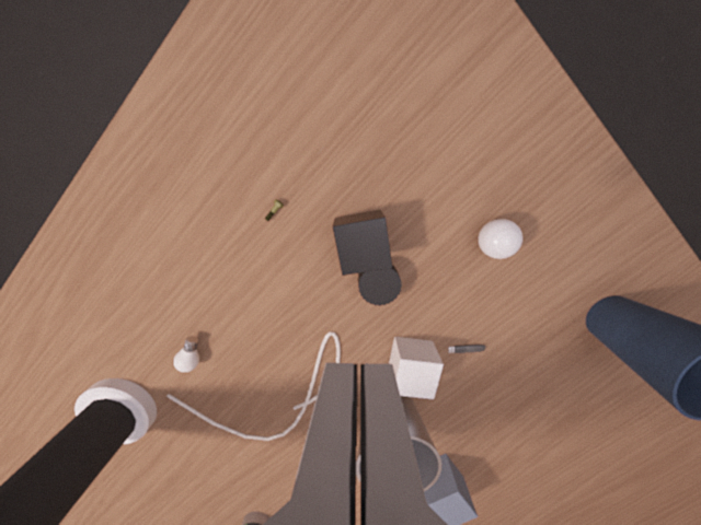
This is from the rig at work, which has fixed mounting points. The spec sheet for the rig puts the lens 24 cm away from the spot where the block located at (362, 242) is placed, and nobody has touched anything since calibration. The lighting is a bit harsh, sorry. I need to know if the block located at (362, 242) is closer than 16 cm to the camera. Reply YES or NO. NO
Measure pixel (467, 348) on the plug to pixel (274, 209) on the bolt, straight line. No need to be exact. 24 cm
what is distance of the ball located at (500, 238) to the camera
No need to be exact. 25 cm
